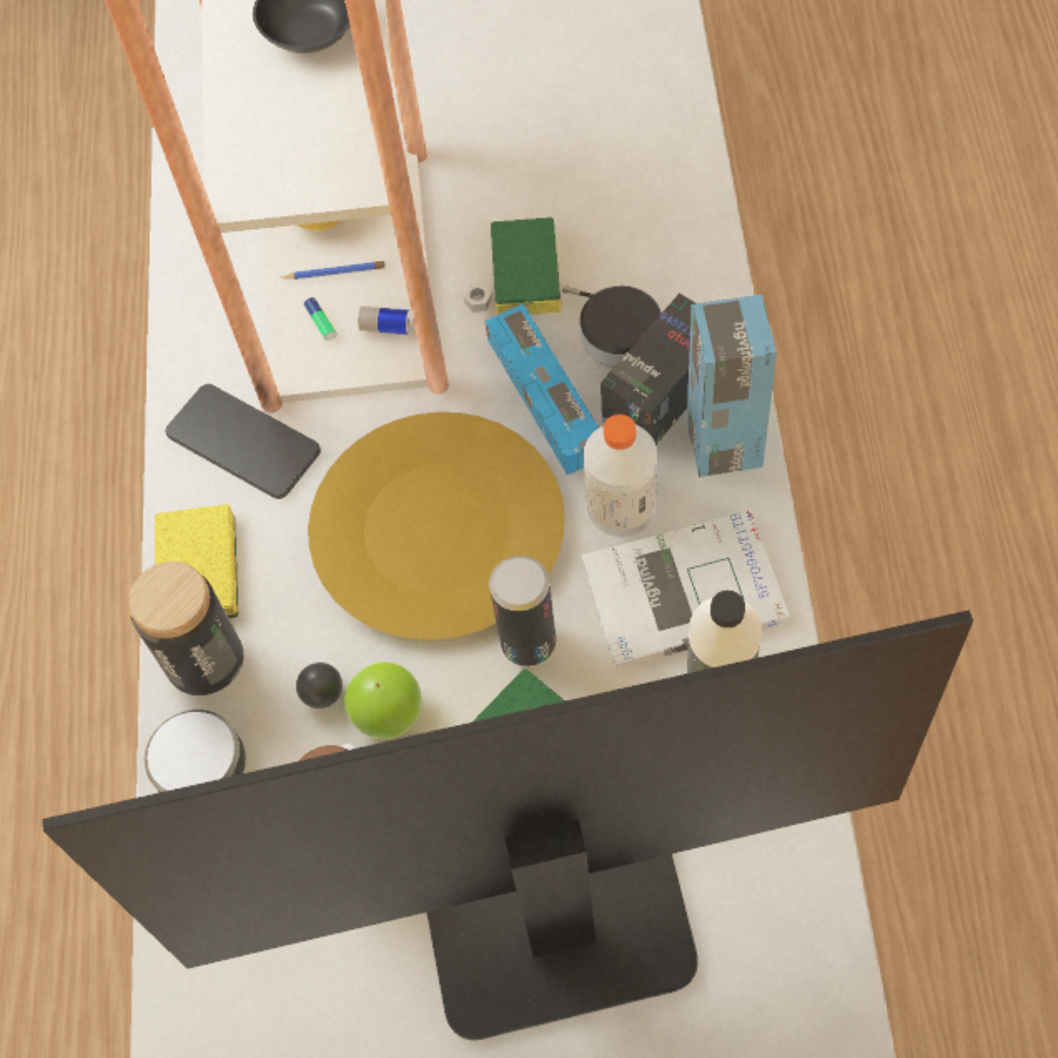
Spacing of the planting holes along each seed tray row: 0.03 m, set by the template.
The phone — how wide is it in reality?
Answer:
approx. 0.07 m
